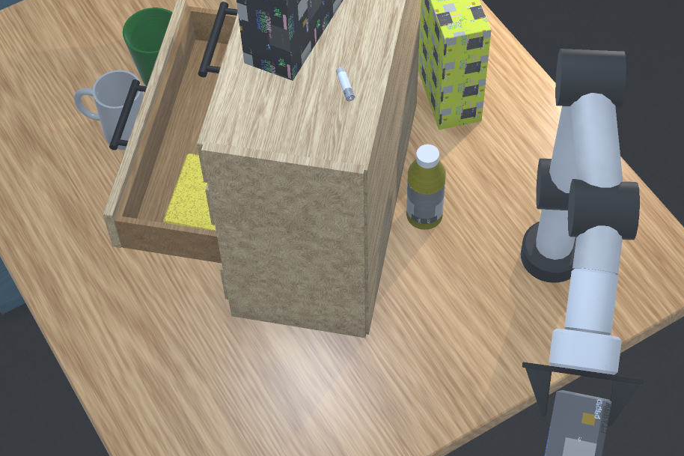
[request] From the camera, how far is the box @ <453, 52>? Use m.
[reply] 1.87 metres
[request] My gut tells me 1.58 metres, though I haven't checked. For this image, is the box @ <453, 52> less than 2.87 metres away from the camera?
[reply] yes
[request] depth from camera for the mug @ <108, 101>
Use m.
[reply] 2 metres
